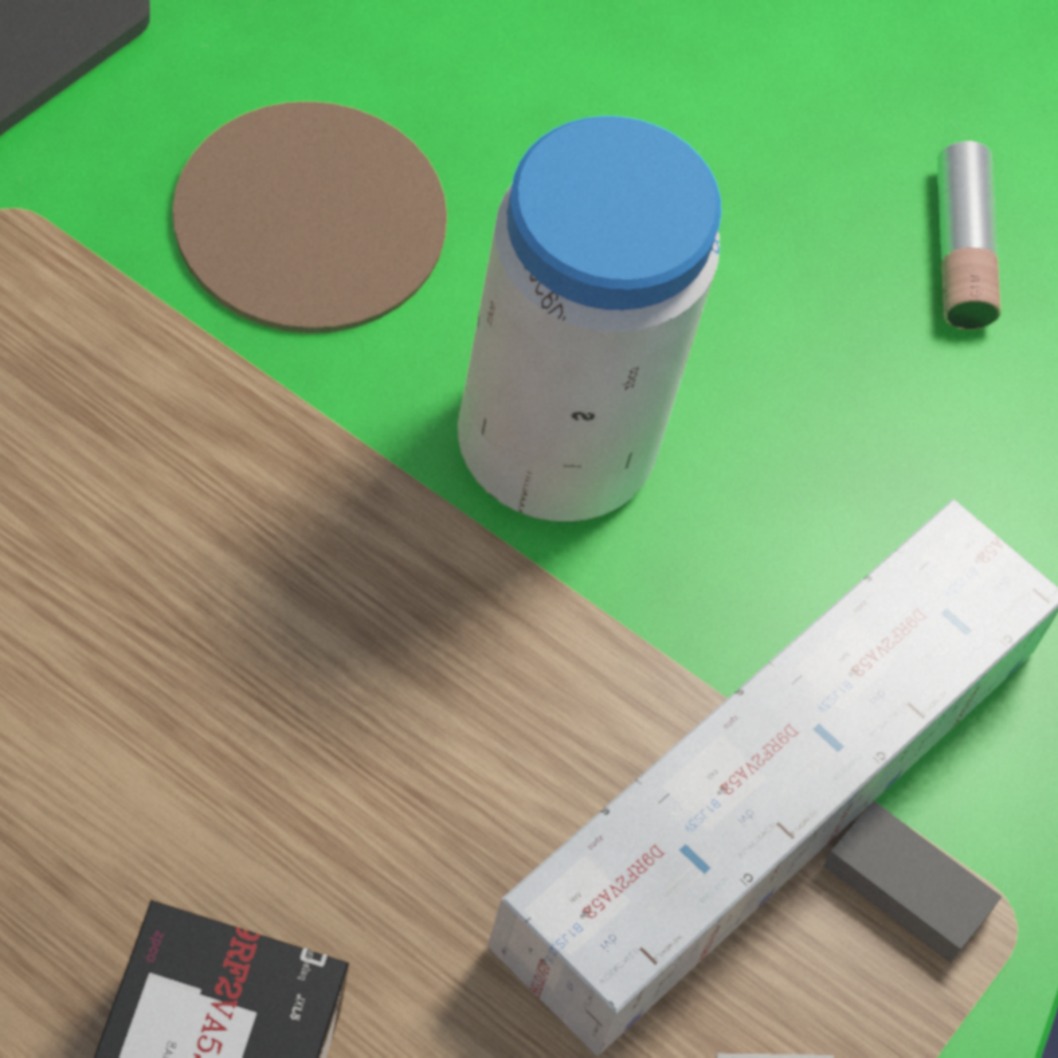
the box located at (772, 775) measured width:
51 mm.
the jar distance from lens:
815 mm.
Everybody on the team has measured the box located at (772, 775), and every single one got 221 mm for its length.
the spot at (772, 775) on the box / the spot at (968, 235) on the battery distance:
249 mm.
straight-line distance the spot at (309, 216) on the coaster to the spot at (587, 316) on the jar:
196 mm.
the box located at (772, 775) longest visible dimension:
221 mm.
